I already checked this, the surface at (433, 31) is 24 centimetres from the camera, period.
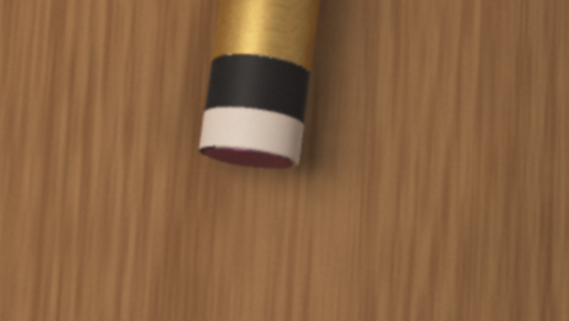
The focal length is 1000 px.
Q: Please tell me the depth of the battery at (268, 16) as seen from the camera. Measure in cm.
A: 20.8 centimetres
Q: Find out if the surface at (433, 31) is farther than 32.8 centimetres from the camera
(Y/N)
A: N
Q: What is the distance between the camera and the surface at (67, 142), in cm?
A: 21.4 centimetres
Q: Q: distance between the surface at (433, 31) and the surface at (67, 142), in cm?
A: 8.9 centimetres
